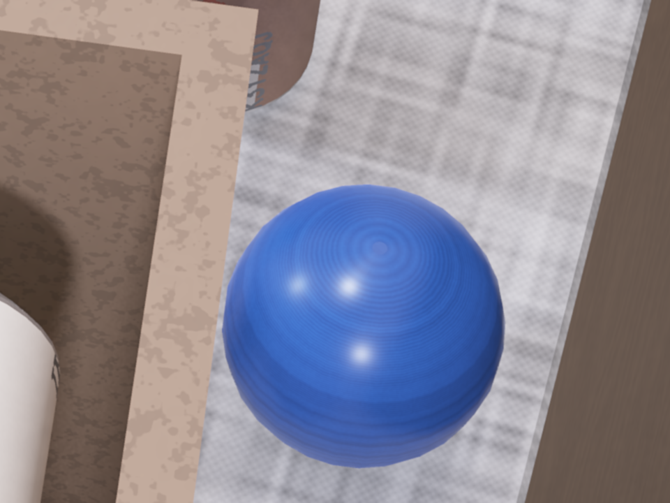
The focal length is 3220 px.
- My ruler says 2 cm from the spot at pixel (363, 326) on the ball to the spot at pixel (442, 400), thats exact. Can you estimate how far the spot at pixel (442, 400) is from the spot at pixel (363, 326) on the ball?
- 2 cm
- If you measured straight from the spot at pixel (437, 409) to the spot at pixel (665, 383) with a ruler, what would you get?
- 72.9 cm
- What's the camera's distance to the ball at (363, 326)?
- 53.6 cm
